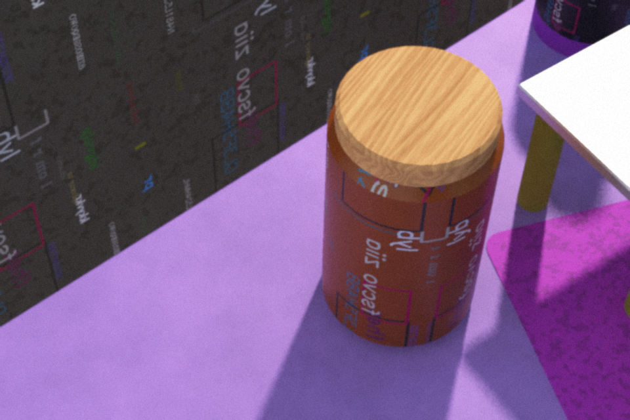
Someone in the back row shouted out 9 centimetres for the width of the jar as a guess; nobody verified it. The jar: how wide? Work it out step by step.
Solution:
Distance ≈ 60.2 cm
Edges: (325, 179), (489, 213)
Apparent size = sqrt((489 - 325)^2 + (213 - 179)^2) = 167 px
Focal length ≈ 1270 px
True size = distance * apparent size / focal length = 60.2 * 167 / 1270 = 7.9 cm
